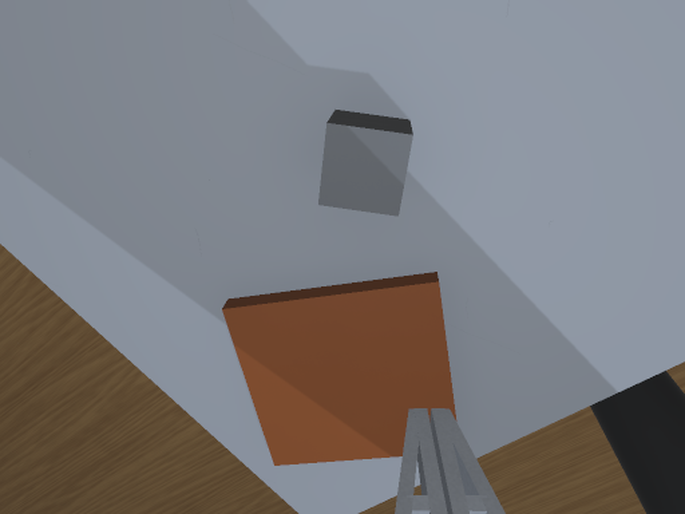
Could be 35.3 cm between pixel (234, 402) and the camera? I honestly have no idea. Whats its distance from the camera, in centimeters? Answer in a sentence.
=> It's roughly 27.2 cm from the lens.
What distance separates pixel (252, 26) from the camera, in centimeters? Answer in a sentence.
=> Pixel (252, 26) sits about 19.1 cm away.
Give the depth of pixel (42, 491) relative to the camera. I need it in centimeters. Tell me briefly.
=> 149.7 cm, roughly.
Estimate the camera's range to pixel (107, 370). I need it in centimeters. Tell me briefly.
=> 127.1 cm or so.
